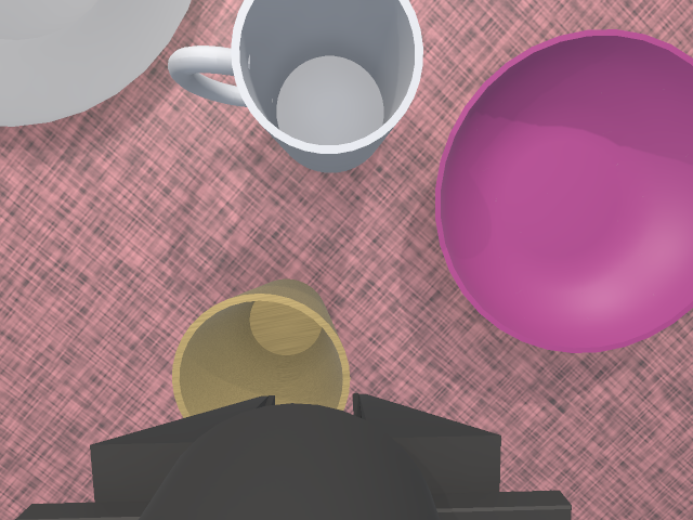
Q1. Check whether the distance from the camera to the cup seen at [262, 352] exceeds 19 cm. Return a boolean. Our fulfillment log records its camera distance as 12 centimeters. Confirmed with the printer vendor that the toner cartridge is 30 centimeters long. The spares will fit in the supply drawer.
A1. false

